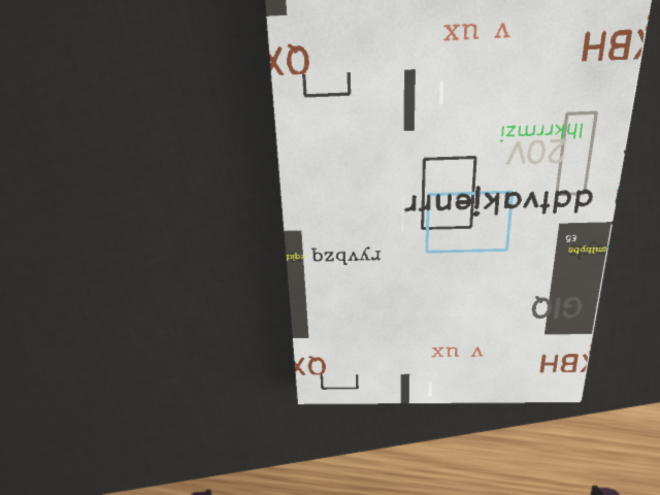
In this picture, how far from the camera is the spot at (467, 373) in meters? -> 0.233
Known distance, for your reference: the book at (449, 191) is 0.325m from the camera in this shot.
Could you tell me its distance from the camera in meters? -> 0.325
